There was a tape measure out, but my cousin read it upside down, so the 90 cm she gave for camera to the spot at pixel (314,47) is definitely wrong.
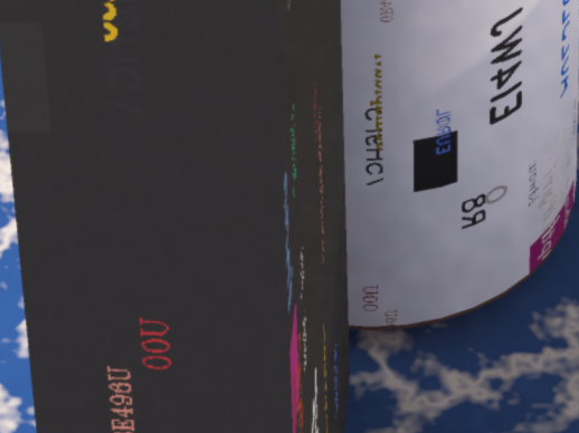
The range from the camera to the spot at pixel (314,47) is 63.2 cm.
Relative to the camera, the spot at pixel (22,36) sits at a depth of 57.1 cm.
